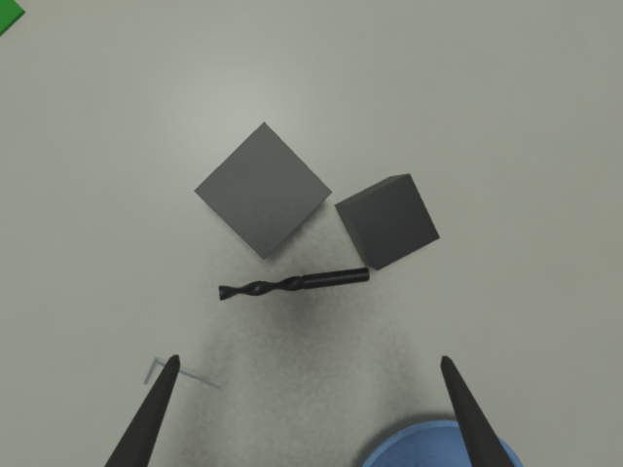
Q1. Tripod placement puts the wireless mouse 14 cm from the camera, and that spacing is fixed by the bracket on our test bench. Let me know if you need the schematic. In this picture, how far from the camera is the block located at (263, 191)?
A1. 20.5 cm.

